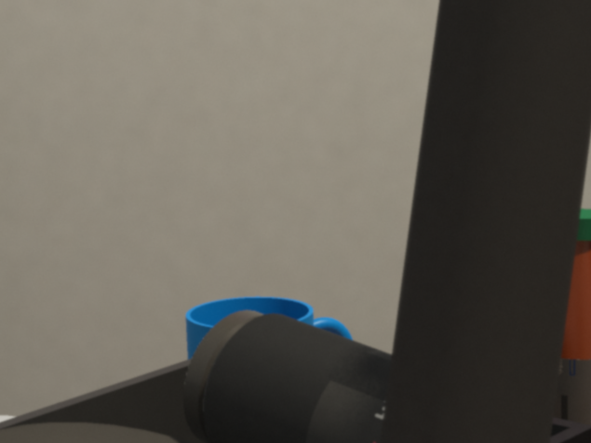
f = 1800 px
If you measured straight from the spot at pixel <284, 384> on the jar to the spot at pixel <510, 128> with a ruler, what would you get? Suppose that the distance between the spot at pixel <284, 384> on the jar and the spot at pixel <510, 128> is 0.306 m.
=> 0.306 m.
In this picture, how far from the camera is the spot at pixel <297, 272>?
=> 3.264 m.
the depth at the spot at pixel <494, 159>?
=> 0.413 m.
